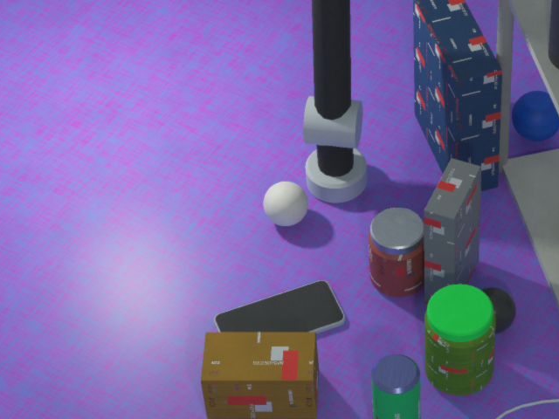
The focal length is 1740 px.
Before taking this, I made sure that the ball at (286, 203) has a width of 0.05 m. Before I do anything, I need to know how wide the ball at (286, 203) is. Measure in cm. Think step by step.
True span = 5.0 cm (from the question)
No estimate is needed, so the answer is 5.0 cm.
